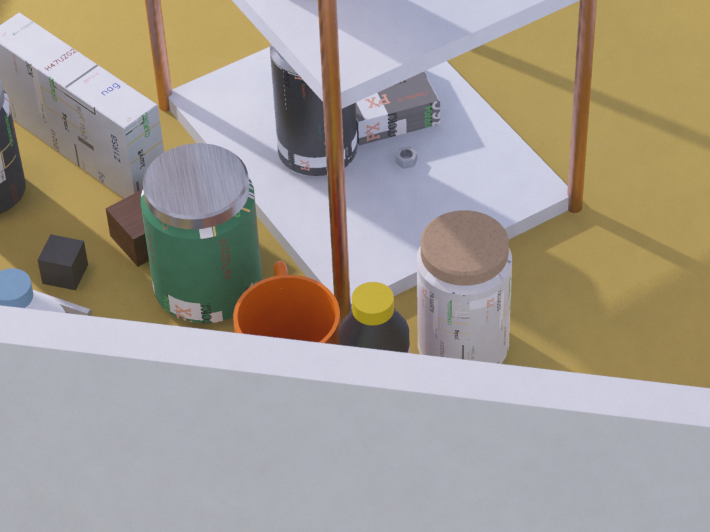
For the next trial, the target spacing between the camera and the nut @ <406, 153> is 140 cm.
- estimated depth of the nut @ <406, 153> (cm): 180
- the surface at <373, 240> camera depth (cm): 174.1
